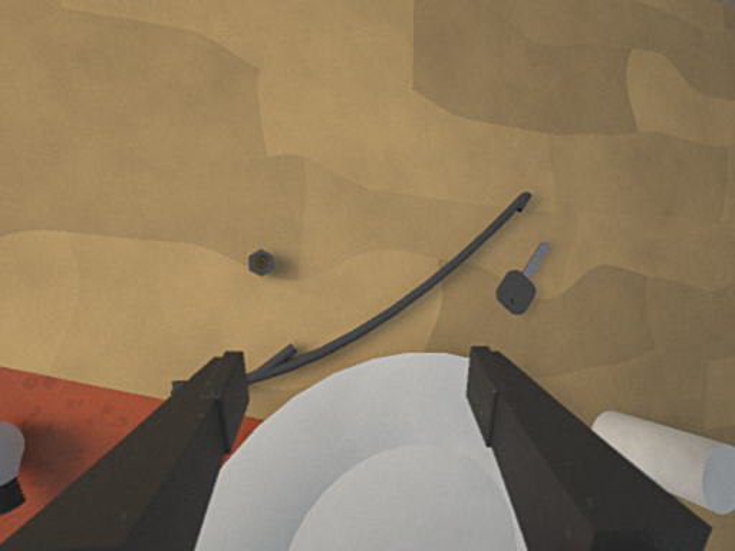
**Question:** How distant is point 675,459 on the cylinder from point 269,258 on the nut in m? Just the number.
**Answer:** 0.262

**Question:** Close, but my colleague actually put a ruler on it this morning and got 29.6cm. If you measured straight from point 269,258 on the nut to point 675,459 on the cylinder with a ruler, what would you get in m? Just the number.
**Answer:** 0.296

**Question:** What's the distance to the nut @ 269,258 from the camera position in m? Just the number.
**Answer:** 0.252

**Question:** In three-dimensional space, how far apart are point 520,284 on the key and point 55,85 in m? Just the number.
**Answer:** 0.32

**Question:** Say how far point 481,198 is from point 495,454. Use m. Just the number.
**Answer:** 0.224

